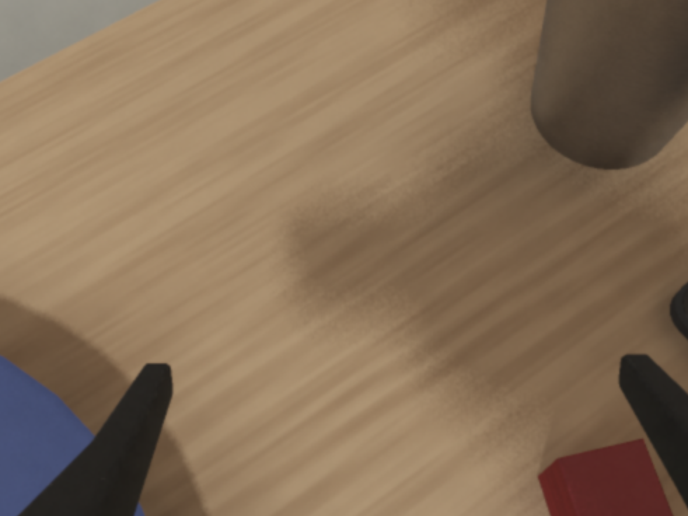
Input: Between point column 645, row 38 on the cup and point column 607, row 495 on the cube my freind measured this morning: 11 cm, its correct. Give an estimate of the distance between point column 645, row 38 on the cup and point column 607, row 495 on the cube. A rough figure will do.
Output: 11 cm.
